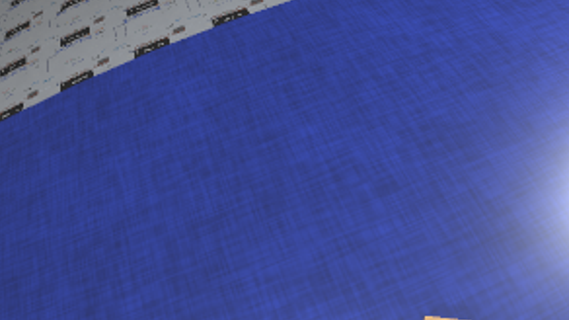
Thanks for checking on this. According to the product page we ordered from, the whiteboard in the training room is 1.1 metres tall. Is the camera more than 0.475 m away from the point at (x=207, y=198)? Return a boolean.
false
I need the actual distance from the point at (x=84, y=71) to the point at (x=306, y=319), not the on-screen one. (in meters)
2.036
